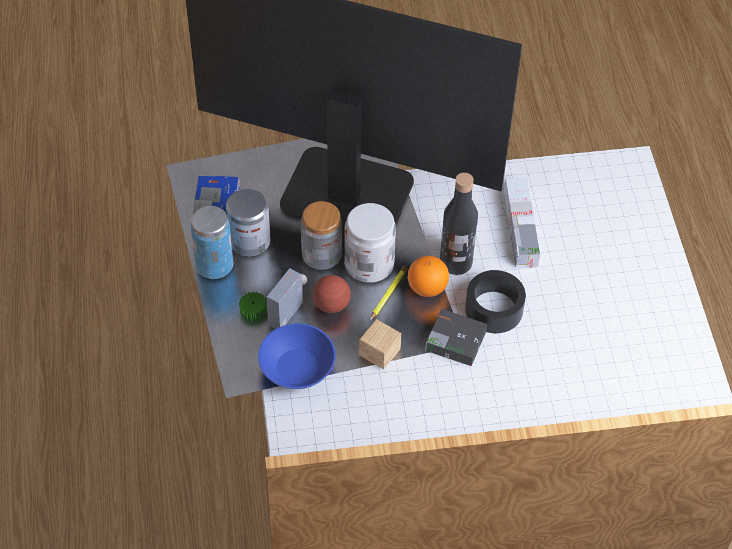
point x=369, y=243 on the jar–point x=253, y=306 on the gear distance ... 0.23 m
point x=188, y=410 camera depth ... 3.52 m
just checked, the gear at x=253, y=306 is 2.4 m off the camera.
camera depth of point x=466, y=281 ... 2.46 m
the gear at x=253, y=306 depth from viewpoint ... 2.4 m
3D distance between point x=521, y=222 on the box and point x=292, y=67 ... 0.47 m
